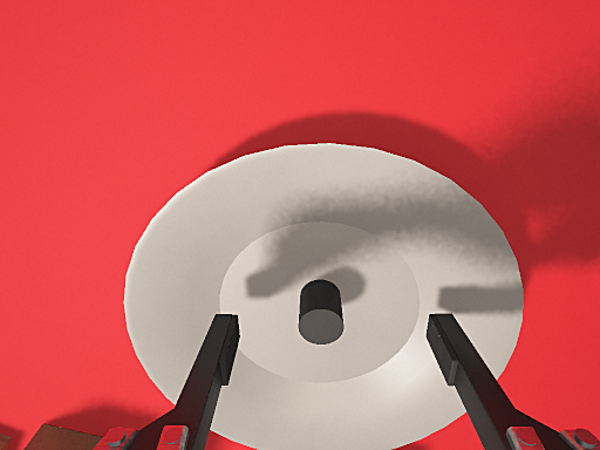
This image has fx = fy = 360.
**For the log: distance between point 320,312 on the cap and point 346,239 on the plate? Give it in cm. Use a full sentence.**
The distance from point 320,312 on the cap to point 346,239 on the plate is 3.2 cm.

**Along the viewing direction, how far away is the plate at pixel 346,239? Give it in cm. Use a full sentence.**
Relative to the camera, the plate at pixel 346,239 sits at a depth of 14.9 cm.

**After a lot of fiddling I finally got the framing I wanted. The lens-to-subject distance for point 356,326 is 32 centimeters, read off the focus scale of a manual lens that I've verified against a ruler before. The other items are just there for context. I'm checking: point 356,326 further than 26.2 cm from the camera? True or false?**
True.

